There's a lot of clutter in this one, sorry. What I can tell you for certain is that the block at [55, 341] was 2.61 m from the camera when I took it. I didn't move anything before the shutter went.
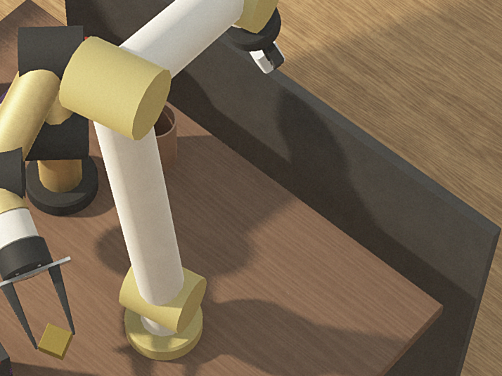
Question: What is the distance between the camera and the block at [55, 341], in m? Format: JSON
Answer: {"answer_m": 2.61}

